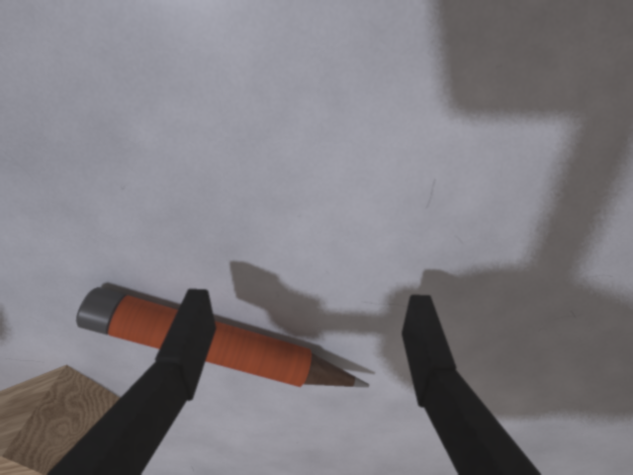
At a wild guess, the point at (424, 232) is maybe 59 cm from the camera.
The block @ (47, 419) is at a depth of 16.4 cm.
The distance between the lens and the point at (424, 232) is 11.9 cm.
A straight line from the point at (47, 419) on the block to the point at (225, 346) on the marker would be 10 cm long.
